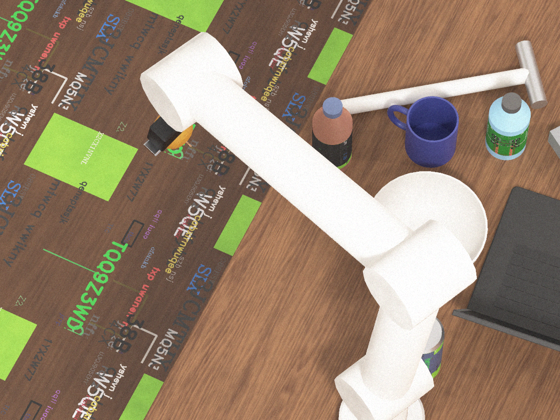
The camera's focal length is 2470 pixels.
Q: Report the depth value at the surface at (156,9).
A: 467 centimeters
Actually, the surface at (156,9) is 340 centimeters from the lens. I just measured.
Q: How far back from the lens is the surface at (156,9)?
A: 340 centimeters
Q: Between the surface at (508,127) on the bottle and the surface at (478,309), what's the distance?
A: 21 centimeters
